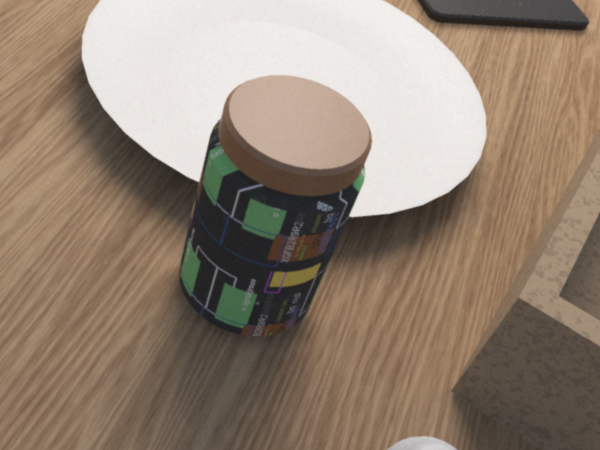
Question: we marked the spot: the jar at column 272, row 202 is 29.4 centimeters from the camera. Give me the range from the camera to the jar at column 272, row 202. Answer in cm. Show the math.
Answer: Depth = 29.4 cm (as stated)
Answer: 29.4 cm
